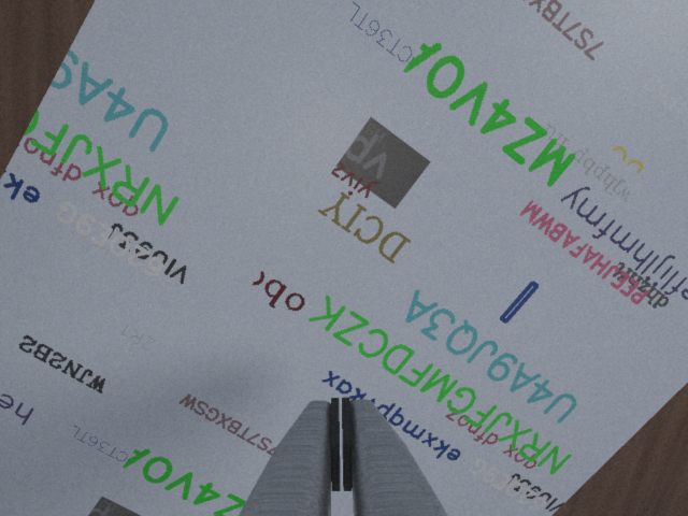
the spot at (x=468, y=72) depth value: 14 cm
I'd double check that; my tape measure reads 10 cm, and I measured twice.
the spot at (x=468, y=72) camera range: 10 cm
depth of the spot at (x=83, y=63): 10 cm
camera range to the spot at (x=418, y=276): 11 cm
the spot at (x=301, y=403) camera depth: 12 cm
